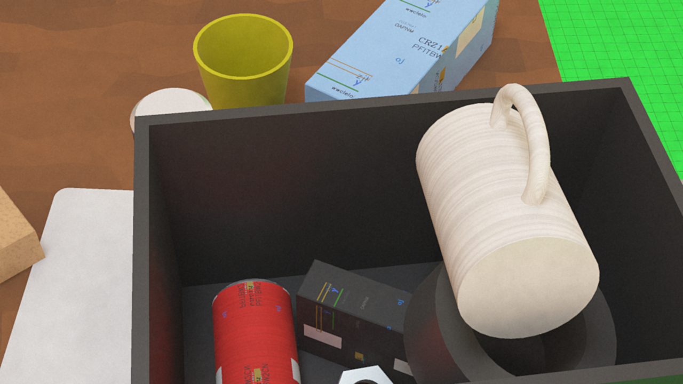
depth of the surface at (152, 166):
51.9 cm
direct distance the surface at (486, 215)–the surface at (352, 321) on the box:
14.9 cm
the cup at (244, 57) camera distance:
74.7 cm
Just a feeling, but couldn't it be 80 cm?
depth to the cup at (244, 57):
74.7 cm
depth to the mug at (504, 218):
43.8 cm
